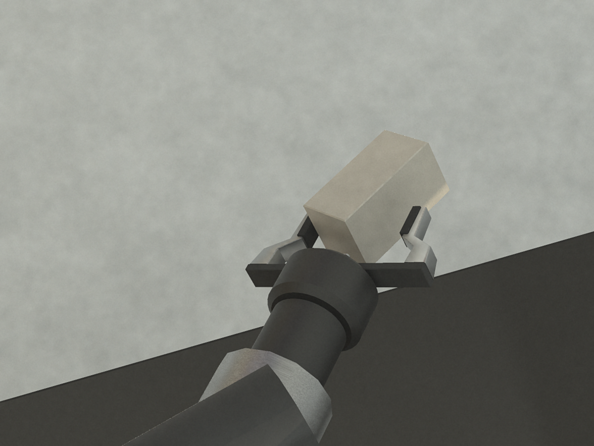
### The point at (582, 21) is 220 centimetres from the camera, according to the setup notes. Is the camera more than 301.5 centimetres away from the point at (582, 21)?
no

